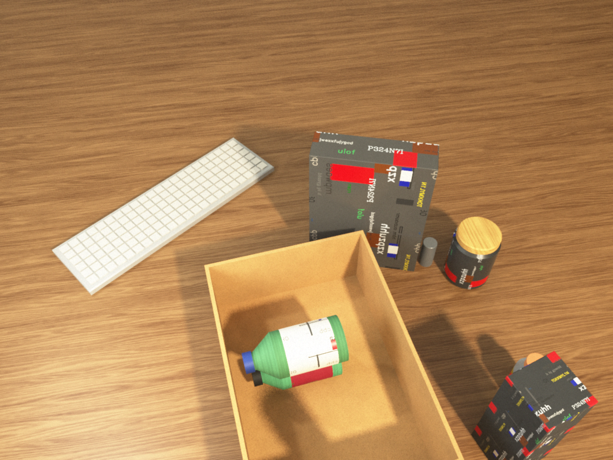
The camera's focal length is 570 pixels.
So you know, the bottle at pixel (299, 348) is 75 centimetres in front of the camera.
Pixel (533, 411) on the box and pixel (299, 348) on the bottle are 29 centimetres apart.
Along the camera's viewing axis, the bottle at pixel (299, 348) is 75 centimetres out.
